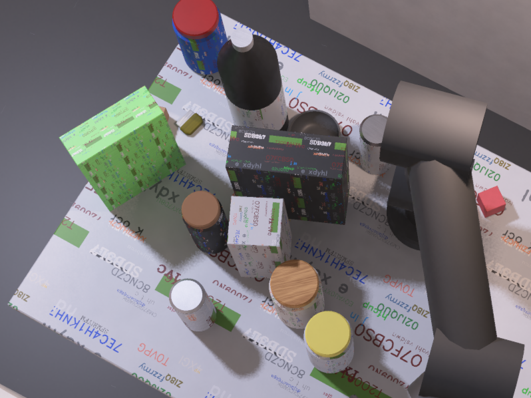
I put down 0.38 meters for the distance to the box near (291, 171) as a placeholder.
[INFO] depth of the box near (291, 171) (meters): 1.66
